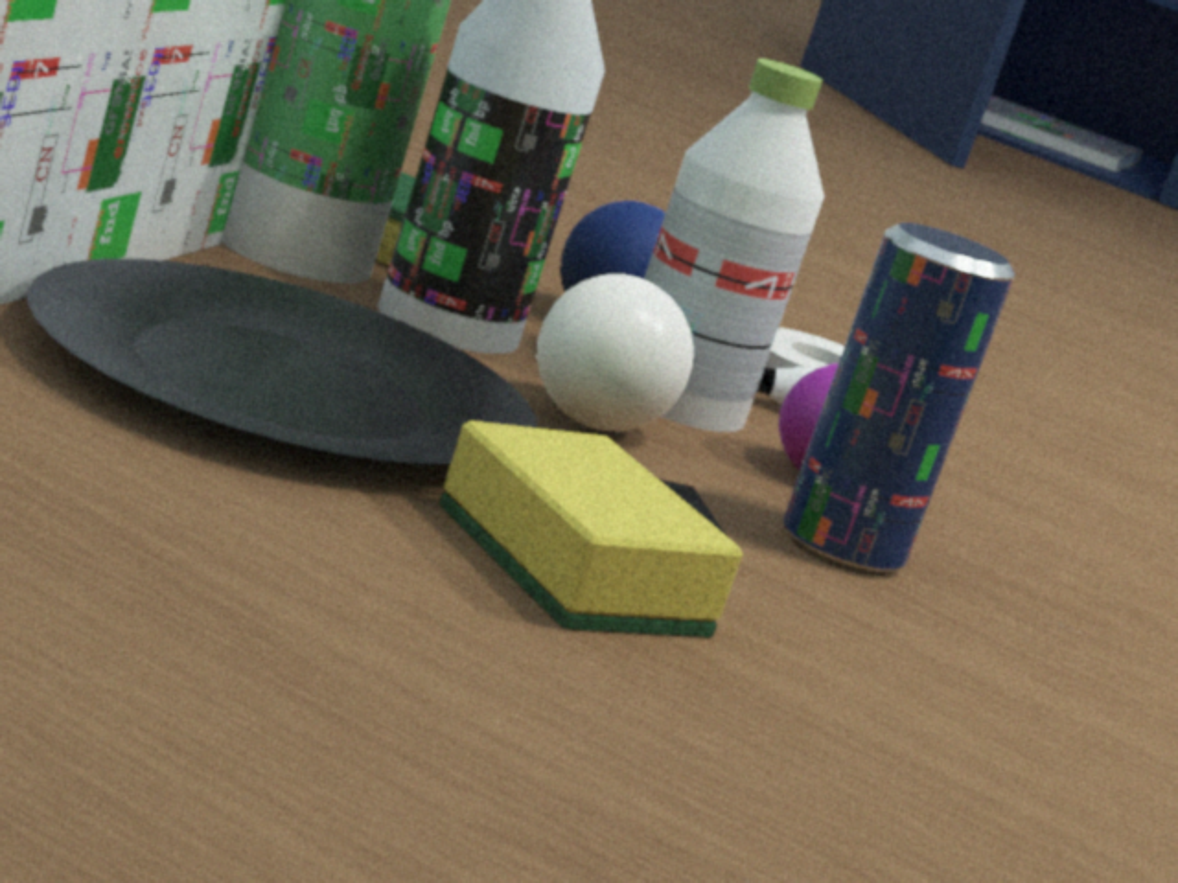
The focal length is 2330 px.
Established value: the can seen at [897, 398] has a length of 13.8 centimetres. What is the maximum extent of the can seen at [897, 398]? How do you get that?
Real span = 13.8 cm (as stated)
There's nothing to calculate: the length is 13.8 cm.
